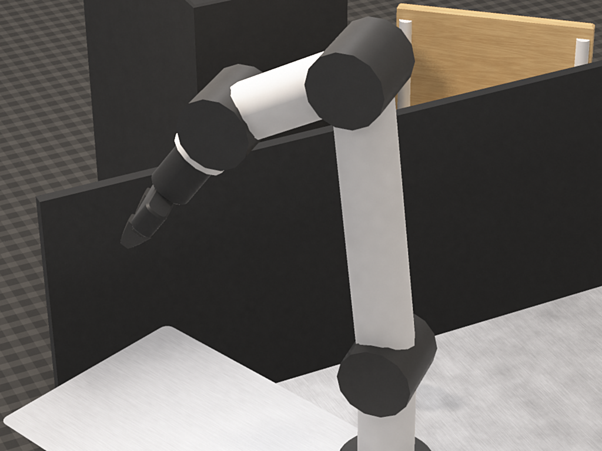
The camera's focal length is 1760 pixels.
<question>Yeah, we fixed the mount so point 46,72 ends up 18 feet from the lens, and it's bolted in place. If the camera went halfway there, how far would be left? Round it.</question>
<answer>9 feet.</answer>
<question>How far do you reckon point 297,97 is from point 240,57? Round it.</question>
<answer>4 feet.</answer>
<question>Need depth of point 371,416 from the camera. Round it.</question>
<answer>8 feet.</answer>
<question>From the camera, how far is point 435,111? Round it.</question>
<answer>10 feet.</answer>
